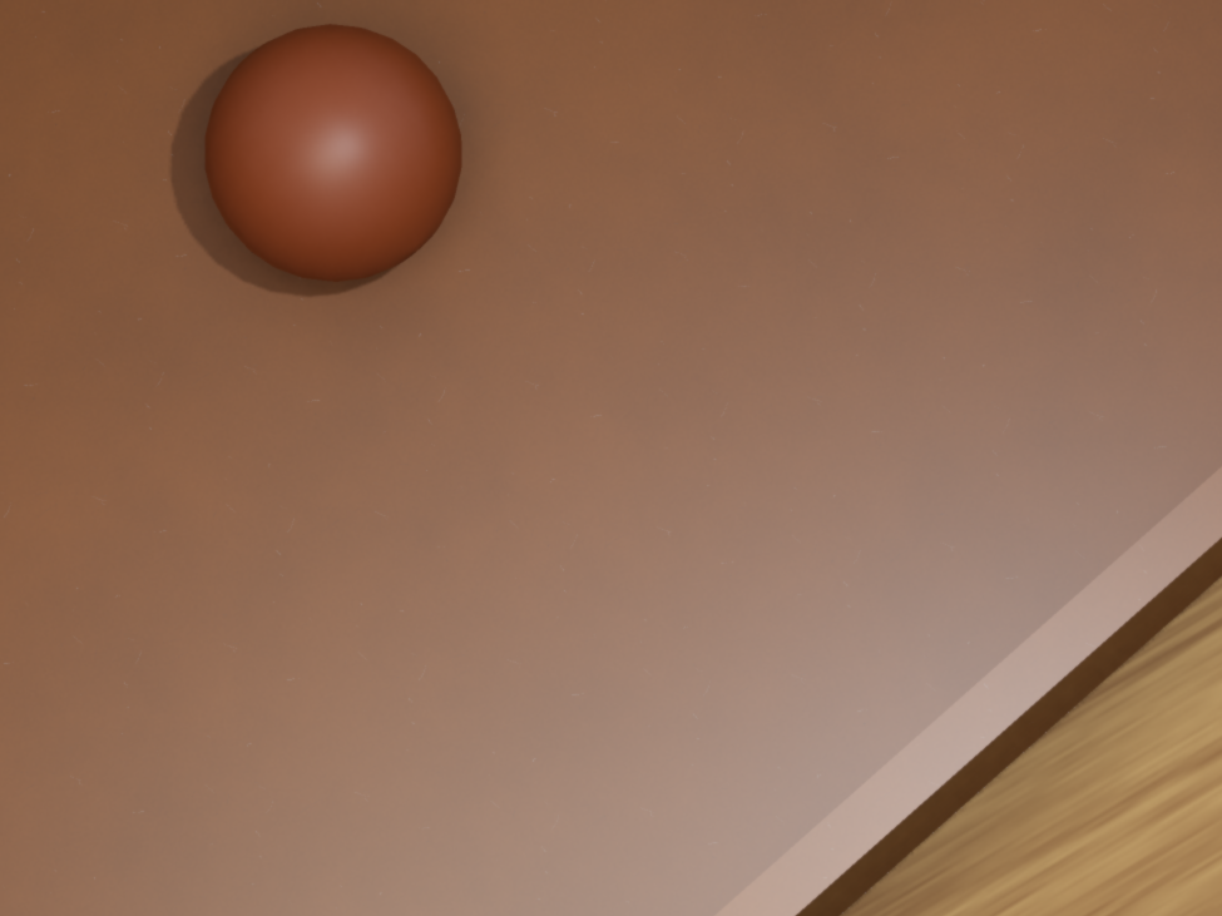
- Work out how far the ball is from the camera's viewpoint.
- 1.64m.
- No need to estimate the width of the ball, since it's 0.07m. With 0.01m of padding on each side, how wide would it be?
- 0.09m.
